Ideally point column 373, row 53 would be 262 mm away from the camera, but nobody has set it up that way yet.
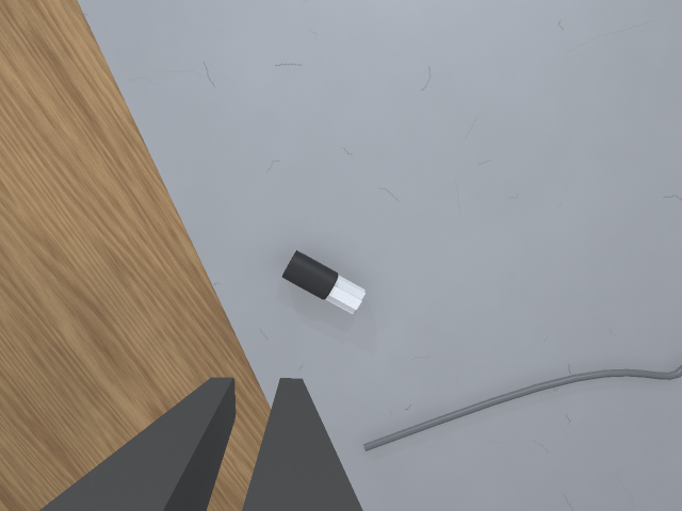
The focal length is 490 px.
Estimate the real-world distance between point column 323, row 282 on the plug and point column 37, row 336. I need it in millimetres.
Around 146 mm
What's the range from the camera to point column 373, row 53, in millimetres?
Around 212 mm
